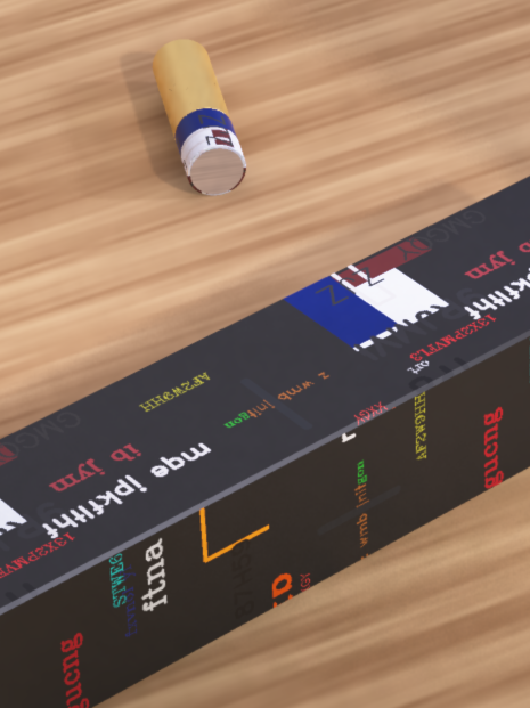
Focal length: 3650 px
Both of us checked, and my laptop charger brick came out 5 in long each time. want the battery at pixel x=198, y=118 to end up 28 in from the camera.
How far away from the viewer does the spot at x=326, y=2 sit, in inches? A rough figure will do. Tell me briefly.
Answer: The depth at the spot at x=326, y=2 is 37 in.
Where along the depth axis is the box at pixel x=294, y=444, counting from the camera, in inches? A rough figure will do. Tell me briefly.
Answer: The depth at the box at pixel x=294, y=444 is 29 in.
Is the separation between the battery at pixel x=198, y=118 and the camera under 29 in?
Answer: no
